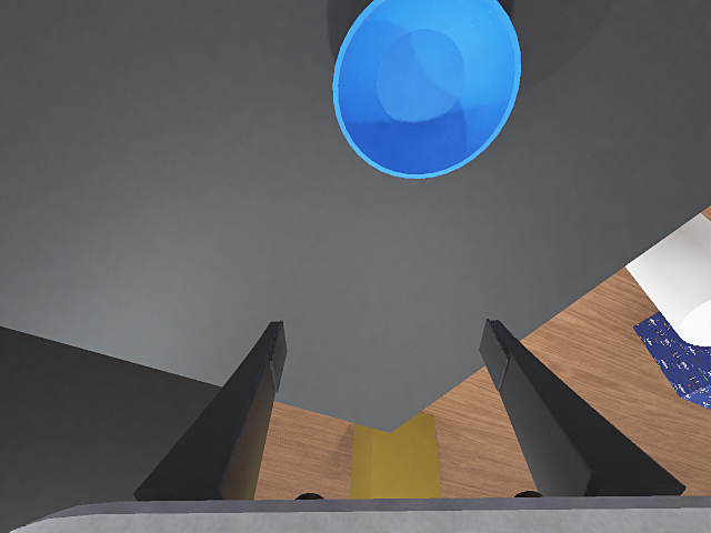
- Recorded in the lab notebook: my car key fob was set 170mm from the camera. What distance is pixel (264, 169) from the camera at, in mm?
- 273mm
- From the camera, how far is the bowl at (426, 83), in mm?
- 220mm
